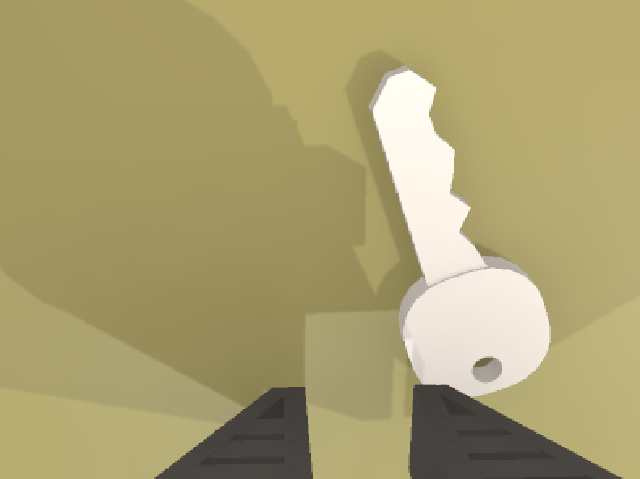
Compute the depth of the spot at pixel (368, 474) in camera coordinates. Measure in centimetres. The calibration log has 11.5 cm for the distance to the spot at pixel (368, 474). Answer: 11.5 cm
